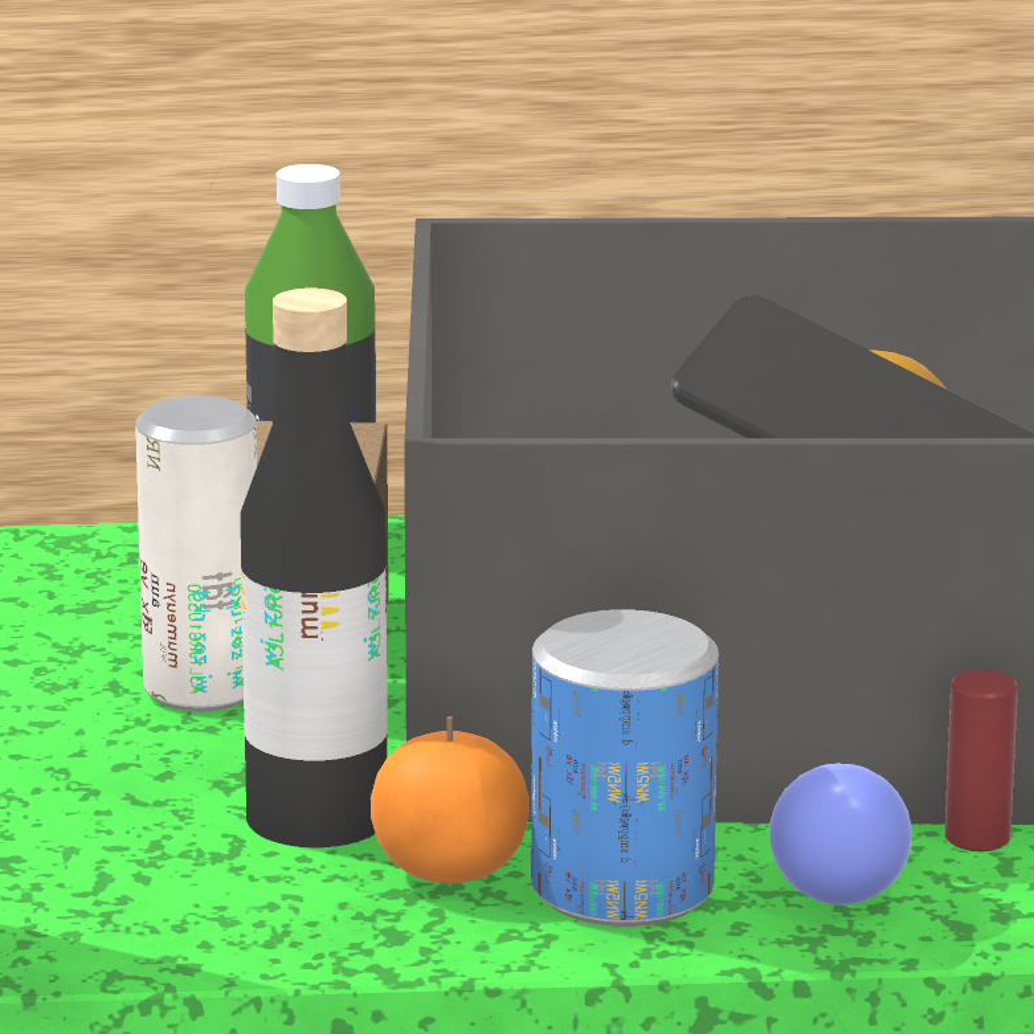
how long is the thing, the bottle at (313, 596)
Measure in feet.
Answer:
about 0.8 feet
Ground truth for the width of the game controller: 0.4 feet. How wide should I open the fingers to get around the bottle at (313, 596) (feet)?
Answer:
about 0.2 feet
